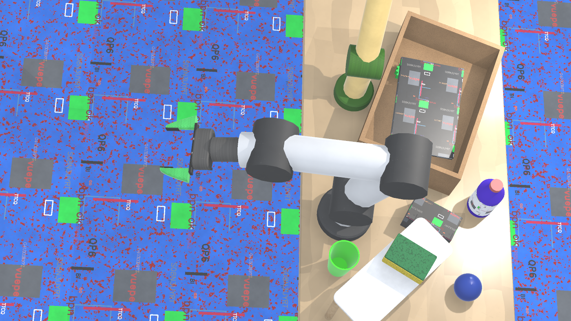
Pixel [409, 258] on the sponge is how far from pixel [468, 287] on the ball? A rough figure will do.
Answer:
~1 ft
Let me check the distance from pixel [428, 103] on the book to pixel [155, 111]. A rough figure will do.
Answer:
~4 ft
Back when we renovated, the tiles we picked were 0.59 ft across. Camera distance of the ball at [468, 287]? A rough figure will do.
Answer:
~9 ft
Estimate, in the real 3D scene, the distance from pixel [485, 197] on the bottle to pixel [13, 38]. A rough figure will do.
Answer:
~6 ft
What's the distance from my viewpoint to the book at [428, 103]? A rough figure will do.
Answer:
~9 ft
